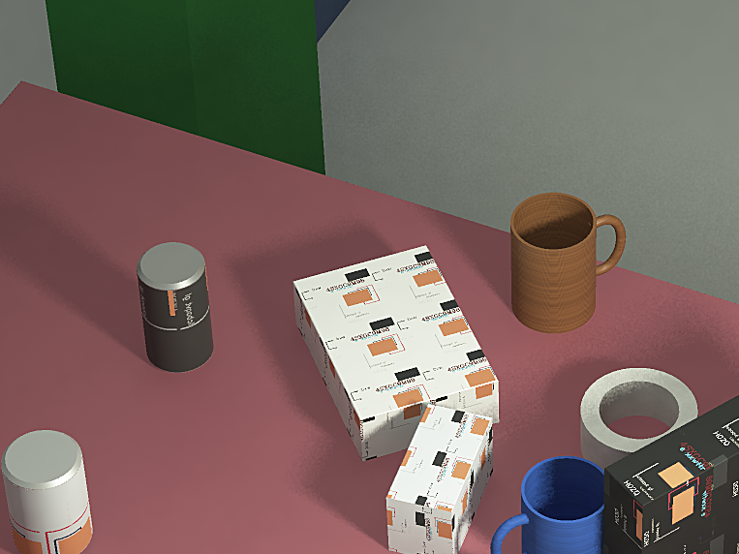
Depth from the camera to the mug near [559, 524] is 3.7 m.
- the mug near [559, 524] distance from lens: 3.7 m
